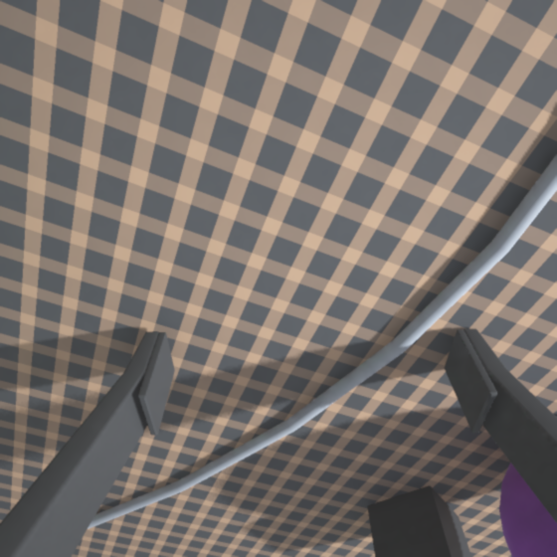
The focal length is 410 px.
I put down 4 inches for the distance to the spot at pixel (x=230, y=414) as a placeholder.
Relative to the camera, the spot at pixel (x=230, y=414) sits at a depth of 6 inches.
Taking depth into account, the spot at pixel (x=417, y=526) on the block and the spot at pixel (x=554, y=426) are 4 inches apart.
